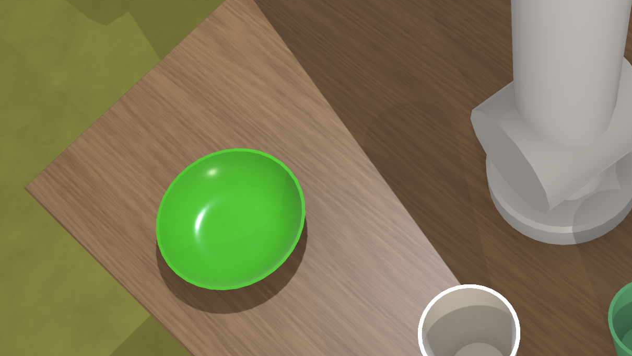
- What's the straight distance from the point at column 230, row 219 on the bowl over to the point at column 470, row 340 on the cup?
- Roughly 25.4 cm in a straight line.
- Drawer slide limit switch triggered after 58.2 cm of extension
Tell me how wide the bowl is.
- It measures about 13.8 cm.
